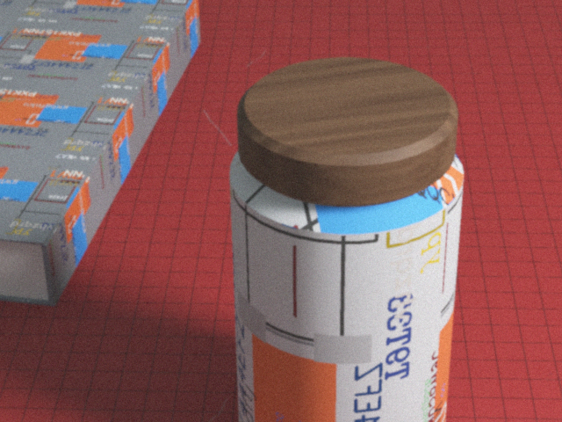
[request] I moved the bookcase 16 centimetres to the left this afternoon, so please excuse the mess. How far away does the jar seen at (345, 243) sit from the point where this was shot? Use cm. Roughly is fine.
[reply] 32 centimetres.
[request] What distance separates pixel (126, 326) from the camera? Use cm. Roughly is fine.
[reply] 45 centimetres.
